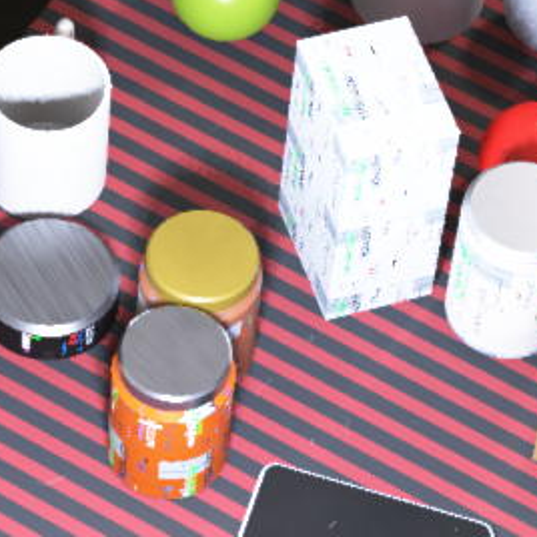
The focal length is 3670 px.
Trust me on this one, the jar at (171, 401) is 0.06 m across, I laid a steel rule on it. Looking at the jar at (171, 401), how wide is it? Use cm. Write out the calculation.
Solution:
True size ≈ 6.0 cm (from the question)
Answer: 6.0 cm
